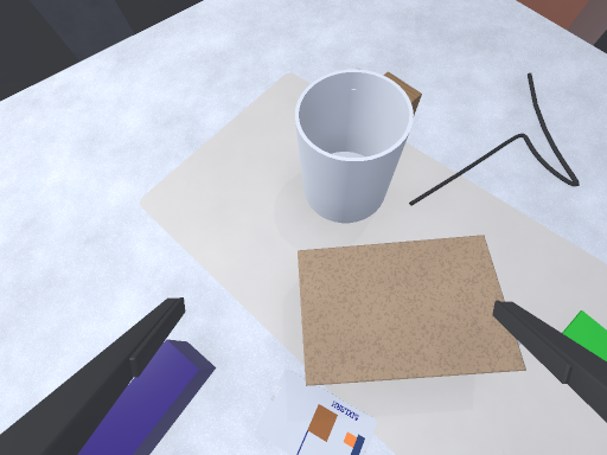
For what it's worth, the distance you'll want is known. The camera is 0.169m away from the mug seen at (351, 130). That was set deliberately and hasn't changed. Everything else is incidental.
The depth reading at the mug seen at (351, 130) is 0.169m.
